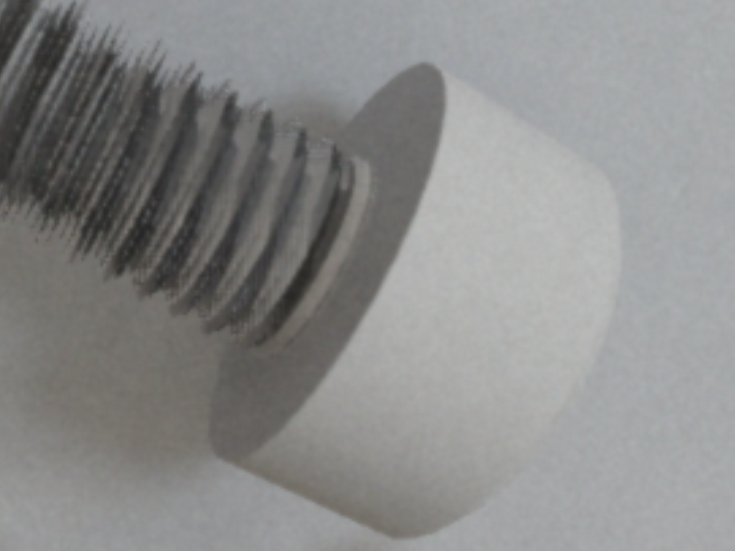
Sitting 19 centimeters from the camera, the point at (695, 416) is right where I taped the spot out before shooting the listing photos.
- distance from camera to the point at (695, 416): 19 centimeters
